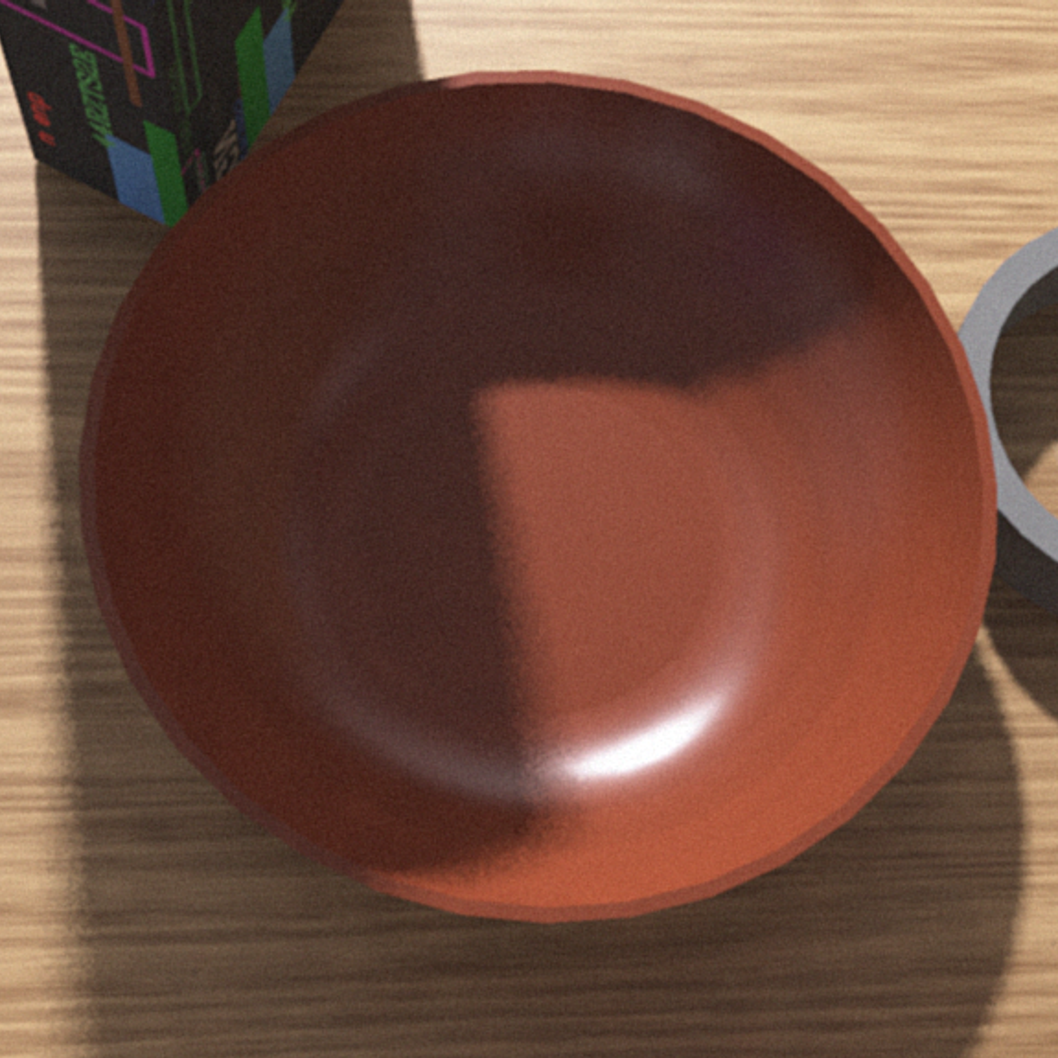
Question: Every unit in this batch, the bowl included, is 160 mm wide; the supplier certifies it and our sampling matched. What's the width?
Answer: 160 mm

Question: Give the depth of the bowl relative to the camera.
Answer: It's 429 mm away.

